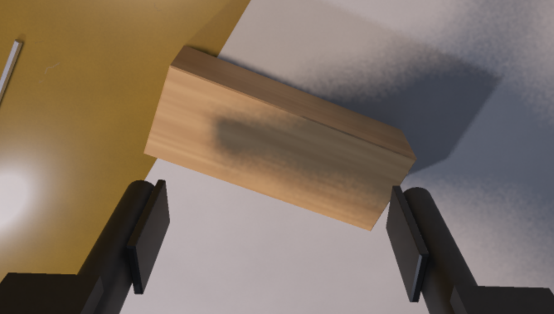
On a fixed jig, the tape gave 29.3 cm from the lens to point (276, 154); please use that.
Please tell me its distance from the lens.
29.3 cm

